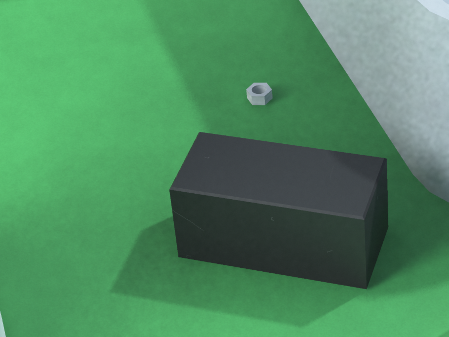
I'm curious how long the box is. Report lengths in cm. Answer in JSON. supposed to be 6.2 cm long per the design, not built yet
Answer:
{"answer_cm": 8.5}
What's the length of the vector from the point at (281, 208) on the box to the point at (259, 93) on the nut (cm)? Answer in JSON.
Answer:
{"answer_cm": 11.9}
